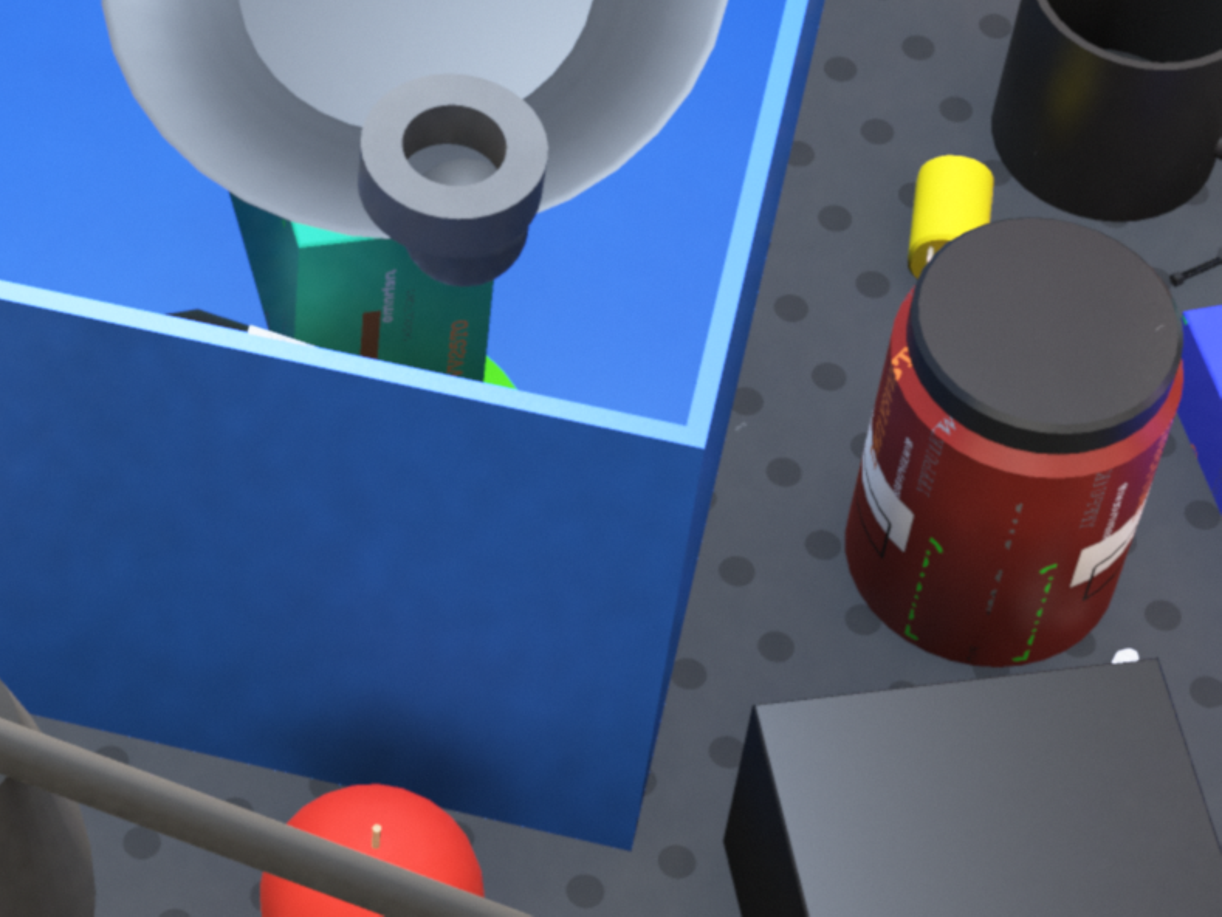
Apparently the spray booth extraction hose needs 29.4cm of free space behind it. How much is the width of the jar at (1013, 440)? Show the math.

Distance ≈ 121.6 cm
Endpoints: (877, 397), (1149, 487)
Size in pixels = √((1149 - 877)² + (487 - 397)²) = 287 px
Focal length ≈ 3940 px
Actual size = distance · size in pixels / focal length = 121.6 · 287 / 3940 = 8.9 cm
